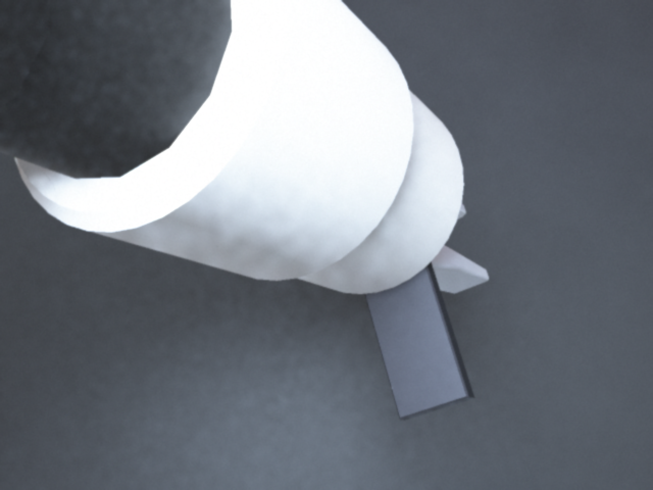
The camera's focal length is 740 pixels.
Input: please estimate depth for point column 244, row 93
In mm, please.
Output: 118
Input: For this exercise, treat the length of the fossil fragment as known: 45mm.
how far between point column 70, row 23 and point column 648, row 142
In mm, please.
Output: 424
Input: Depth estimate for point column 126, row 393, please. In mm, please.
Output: 410
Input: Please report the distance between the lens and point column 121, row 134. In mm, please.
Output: 116
